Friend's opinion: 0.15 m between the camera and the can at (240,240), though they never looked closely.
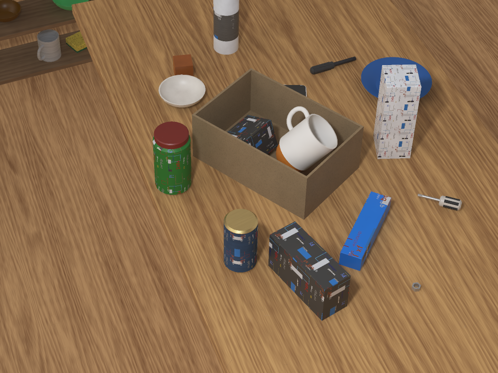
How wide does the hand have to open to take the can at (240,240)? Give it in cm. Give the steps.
Depth ~ 225.8 cm
Edges: (223, 240), (257, 240)
Size in pixels = 257 - 223 = 34 px
Focal length ~ 1170 px
Actual size = depth * size in pixels / focal length = 225.8 * 34 / 1170 = 6.6 cm
